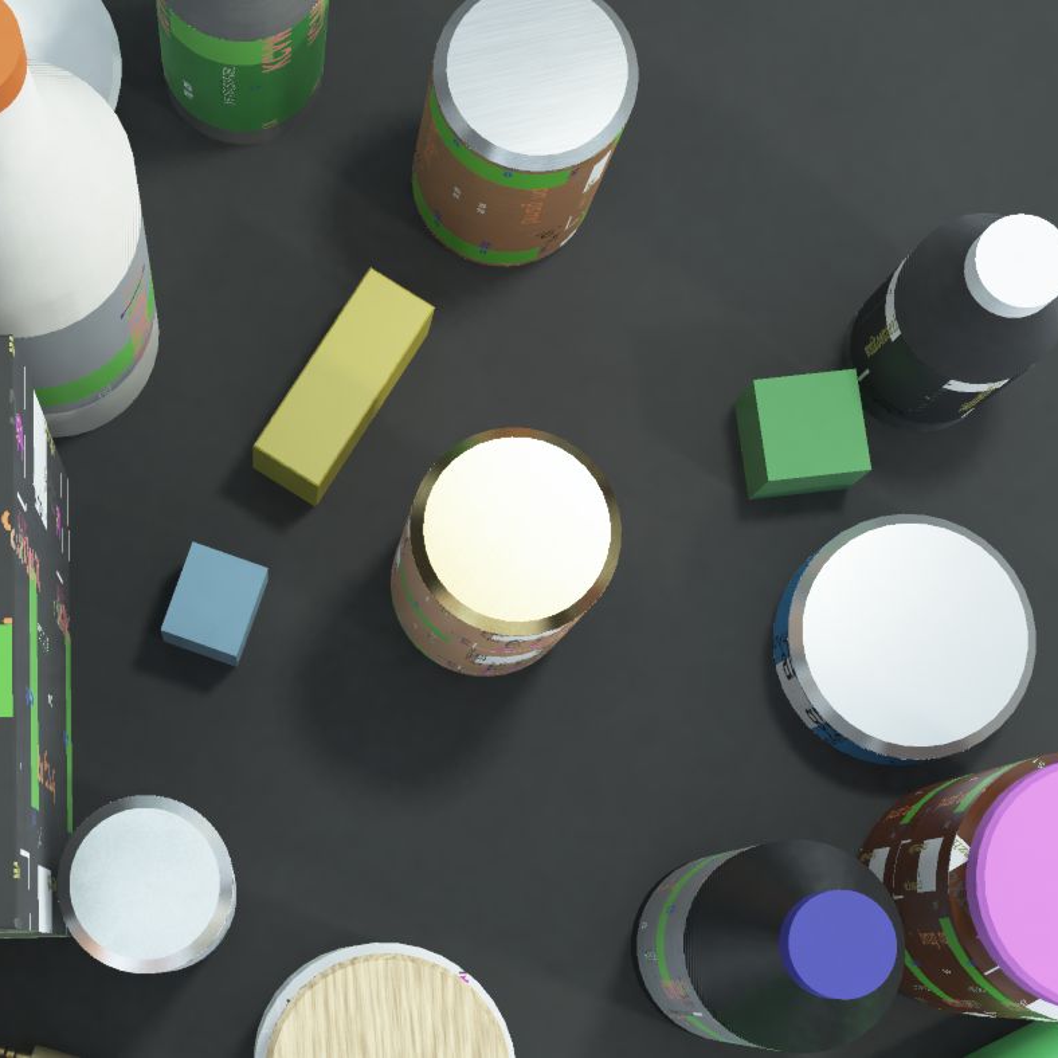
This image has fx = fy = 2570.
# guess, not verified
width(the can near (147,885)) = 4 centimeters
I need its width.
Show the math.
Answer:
Depth: about 76.7 cm
Opposite edges: (58, 884), (235, 884)
Size in pixels = 235 - 58 = 177 px
Actual size = depth * size in pixels / focal length = 76.7 * 177 / 2570 = 5.3 cm
